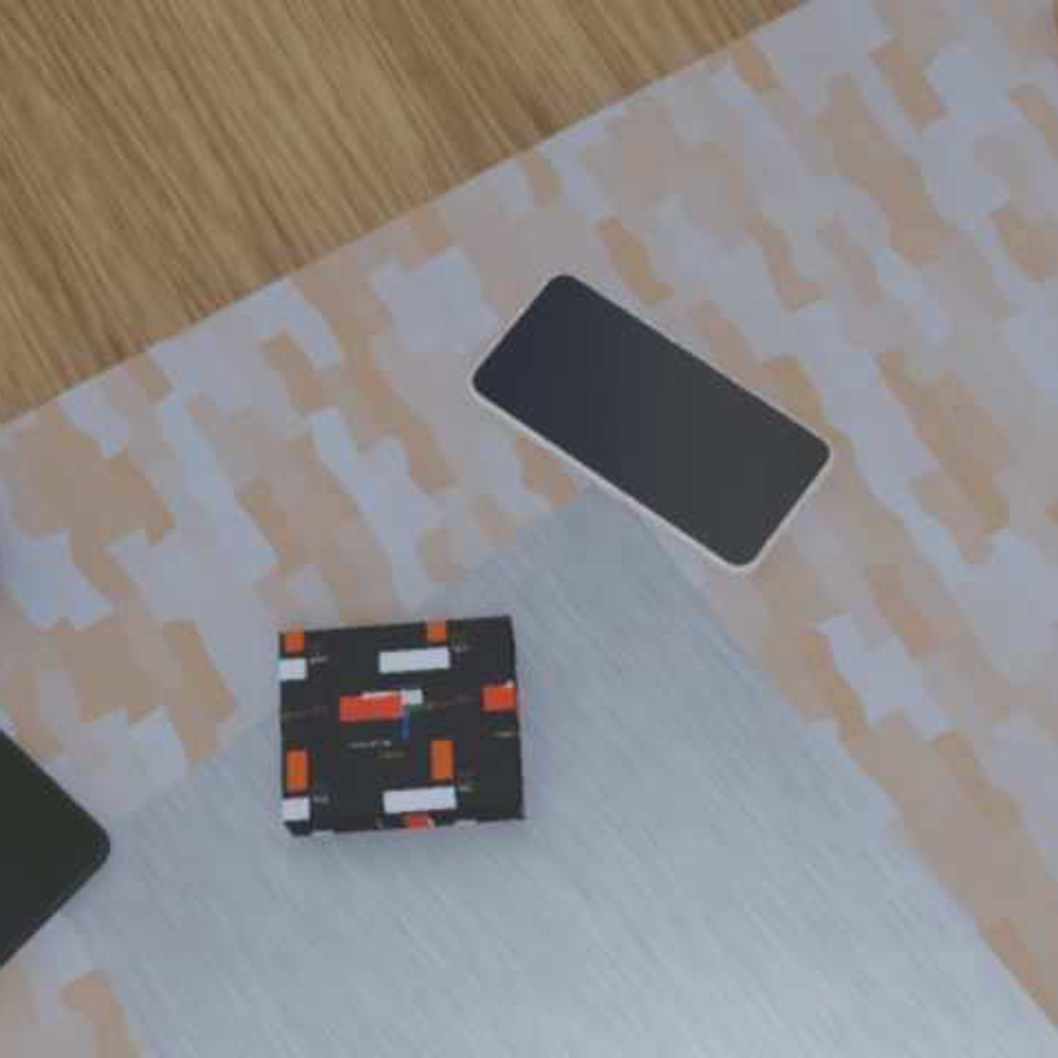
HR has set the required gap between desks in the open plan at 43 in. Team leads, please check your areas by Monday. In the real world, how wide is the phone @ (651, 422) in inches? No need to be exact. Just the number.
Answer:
3
